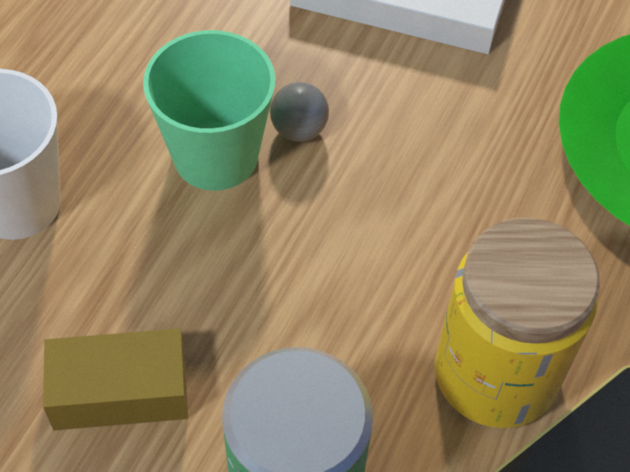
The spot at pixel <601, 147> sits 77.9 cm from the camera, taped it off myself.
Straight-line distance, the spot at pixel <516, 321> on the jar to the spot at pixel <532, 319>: 0.8 cm.
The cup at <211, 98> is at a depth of 77.3 cm.
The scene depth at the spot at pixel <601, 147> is 77.9 cm.
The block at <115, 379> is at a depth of 65.4 cm.
